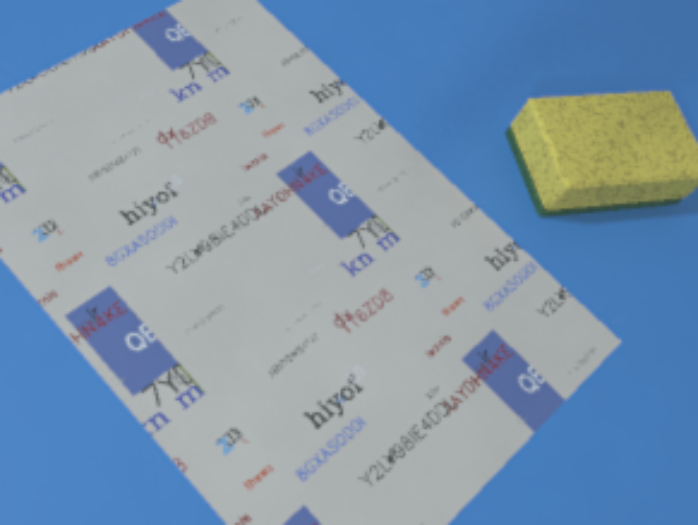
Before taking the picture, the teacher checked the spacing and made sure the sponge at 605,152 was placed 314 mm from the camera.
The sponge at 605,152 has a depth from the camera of 314 mm.
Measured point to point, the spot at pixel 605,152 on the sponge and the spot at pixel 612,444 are 117 mm apart.
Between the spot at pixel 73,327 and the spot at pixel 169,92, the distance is 112 mm.
